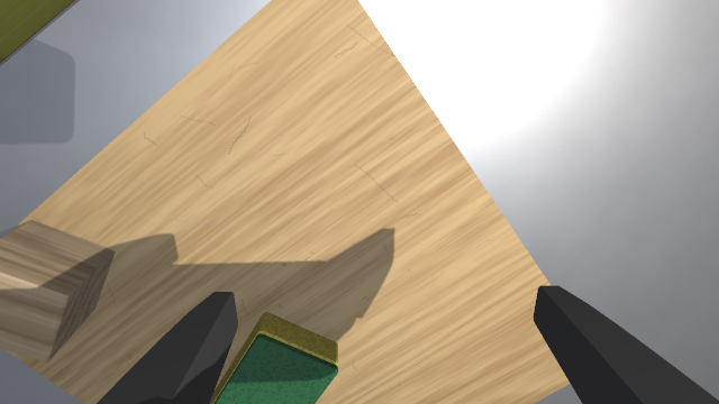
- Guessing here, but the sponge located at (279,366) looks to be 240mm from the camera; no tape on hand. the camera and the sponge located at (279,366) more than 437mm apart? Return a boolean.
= false
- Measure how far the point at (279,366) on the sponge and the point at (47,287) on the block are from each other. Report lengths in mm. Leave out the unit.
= 144
